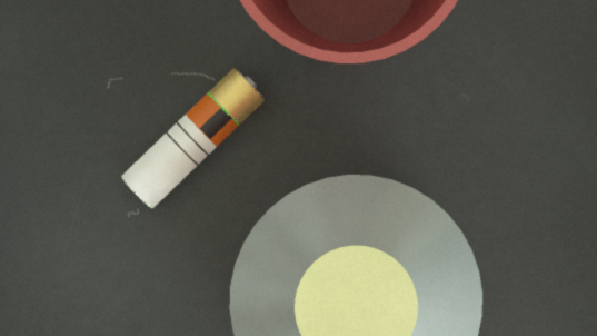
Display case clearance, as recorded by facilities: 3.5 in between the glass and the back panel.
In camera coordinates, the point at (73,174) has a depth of 24.4 in.
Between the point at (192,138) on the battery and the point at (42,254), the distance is 2.5 in.
